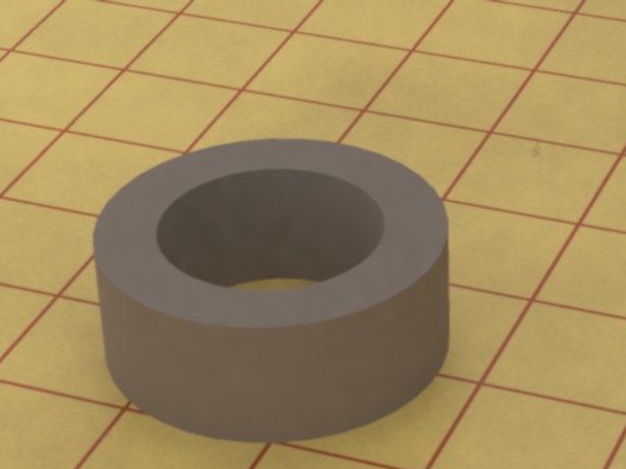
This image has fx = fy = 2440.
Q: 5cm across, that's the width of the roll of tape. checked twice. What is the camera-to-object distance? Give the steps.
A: Actual size = 5.0 cm (as stated)
Endpoints: (98, 293), (448, 287)
Size in pixels = √((448 − 98)² + (293 − 287)²) = 350 px
Depth = focal length × actual size / size in pixels = 2440 × 5.0 / 350 = 34.9 cm
